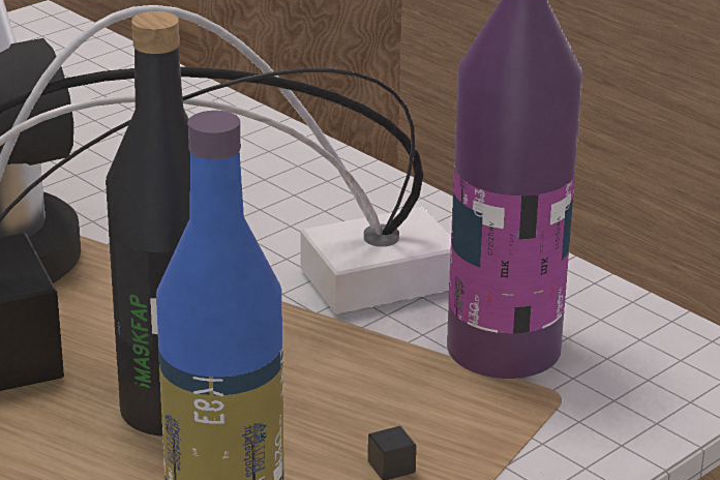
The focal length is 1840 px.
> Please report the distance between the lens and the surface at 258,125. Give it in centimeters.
175 cm
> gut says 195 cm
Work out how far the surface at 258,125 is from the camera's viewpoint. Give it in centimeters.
175 cm
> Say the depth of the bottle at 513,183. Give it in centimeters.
129 cm
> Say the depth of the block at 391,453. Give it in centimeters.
125 cm
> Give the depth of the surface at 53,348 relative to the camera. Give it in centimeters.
135 cm
